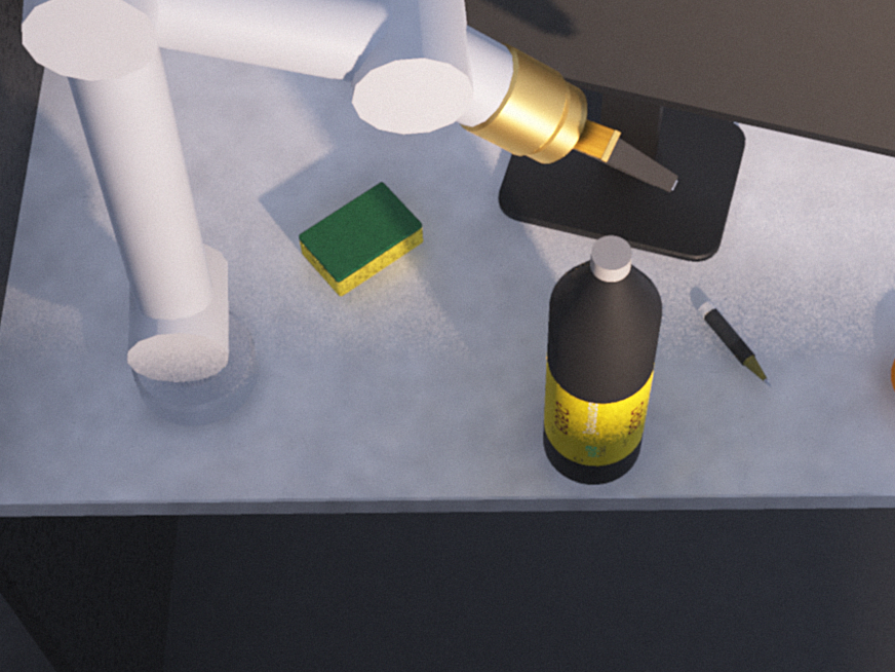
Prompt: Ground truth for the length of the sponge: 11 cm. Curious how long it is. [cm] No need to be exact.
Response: 11

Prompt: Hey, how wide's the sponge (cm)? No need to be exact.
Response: 8

